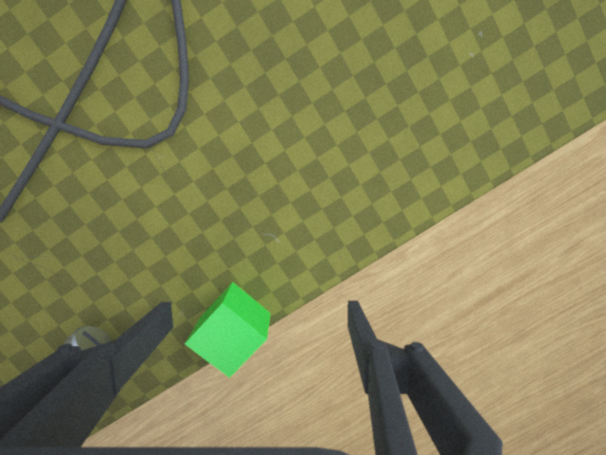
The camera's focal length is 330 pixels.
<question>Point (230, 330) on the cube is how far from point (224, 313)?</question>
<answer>0.009 meters.</answer>
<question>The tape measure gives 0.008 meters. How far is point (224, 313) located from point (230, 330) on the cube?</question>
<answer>0.008 meters.</answer>
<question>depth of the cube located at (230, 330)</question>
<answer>0.137 meters.</answer>
